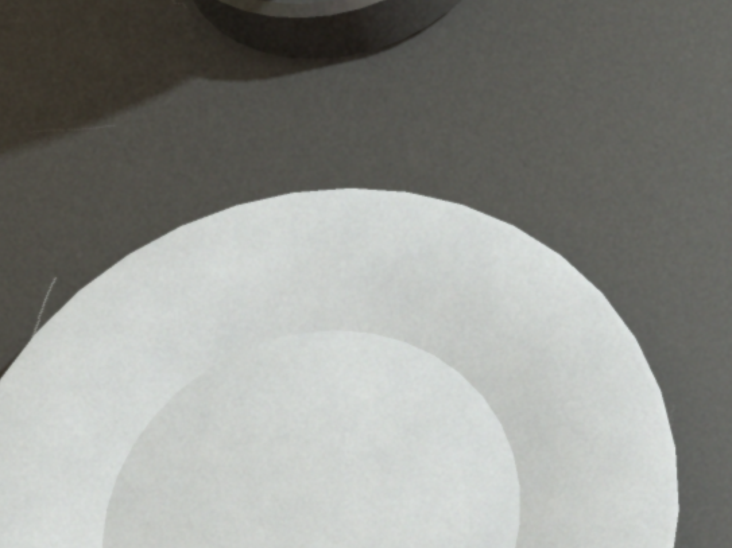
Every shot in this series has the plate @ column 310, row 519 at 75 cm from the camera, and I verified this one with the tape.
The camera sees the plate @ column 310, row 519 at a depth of 75 cm.
